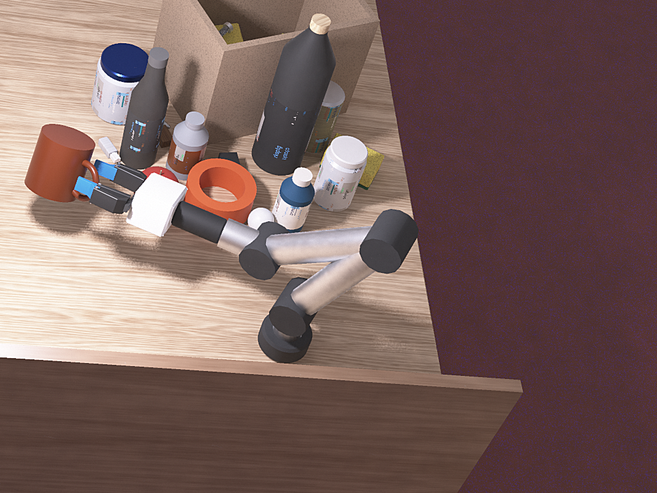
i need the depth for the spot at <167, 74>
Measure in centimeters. 230 cm.
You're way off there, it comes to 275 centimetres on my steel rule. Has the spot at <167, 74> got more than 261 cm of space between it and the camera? Yes.
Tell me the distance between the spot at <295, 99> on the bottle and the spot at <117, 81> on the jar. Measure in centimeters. 35 cm.
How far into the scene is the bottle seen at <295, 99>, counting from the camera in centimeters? 255 cm.
